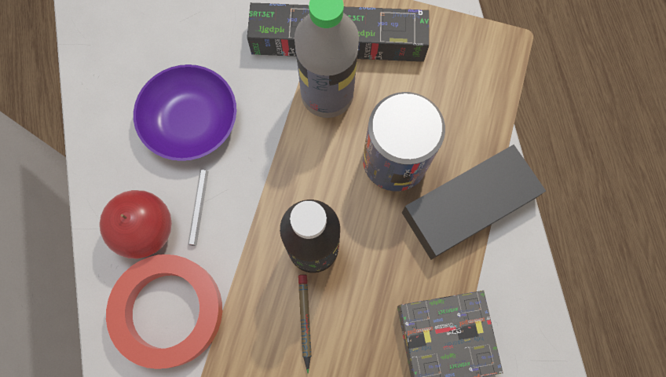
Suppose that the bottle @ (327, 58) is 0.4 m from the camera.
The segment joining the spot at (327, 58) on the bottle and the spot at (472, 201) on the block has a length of 0.16 m.
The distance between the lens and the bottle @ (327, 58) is 0.4 m.
